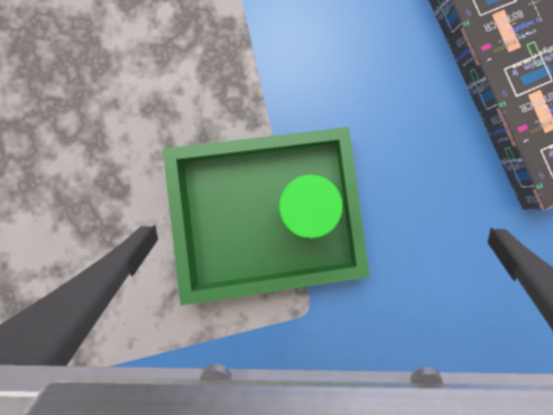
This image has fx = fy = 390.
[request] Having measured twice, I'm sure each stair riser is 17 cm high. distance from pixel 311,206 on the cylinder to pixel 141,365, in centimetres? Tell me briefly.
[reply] Straight-line distance, pixel 311,206 on the cylinder to pixel 141,365: 14.9 cm.
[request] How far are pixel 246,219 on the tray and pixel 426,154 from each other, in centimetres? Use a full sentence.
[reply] As the crow flies, pixel 246,219 on the tray to pixel 426,154 is 12.3 cm.
